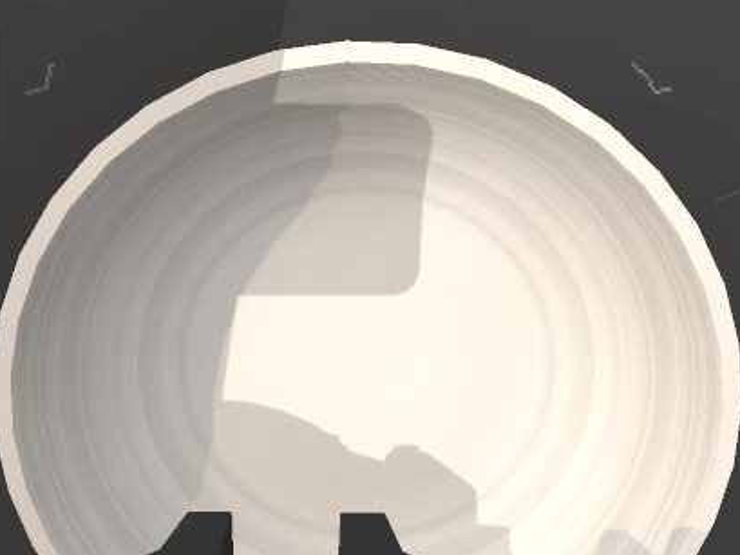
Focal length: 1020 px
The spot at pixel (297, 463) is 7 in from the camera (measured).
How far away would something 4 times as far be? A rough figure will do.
28 in
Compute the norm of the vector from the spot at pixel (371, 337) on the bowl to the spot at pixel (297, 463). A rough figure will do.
about 1 in
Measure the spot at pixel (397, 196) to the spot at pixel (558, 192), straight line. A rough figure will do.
about 1 in
